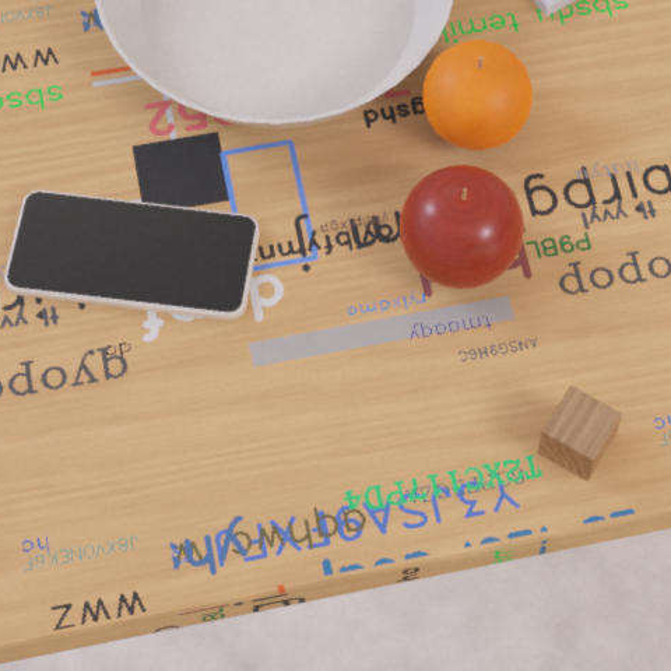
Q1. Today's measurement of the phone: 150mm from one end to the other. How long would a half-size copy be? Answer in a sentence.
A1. It works out to 75mm.

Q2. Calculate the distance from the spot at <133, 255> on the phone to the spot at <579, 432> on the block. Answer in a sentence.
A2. Between the spot at <133, 255> on the phone and the spot at <579, 432> on the block, the distance is 302mm.

